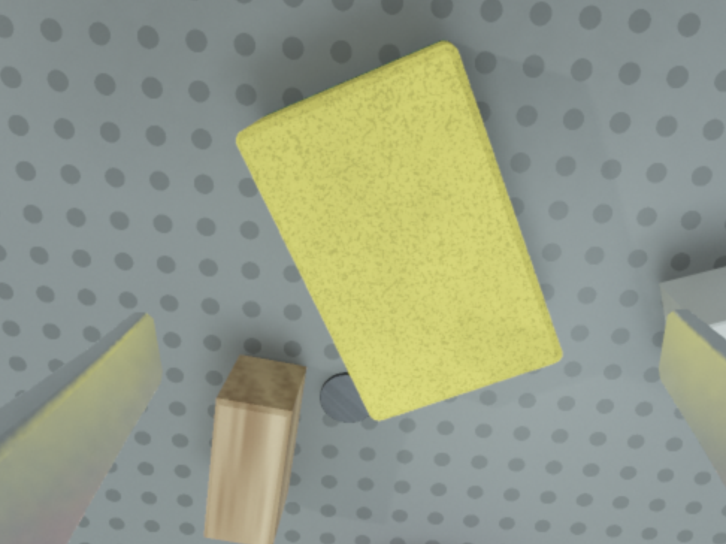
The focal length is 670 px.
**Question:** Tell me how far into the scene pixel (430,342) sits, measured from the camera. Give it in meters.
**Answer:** 0.18

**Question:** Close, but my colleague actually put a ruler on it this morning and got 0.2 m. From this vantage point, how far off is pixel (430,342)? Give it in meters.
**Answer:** 0.2

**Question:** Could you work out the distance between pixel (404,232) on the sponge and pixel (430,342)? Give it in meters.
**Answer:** 0.036

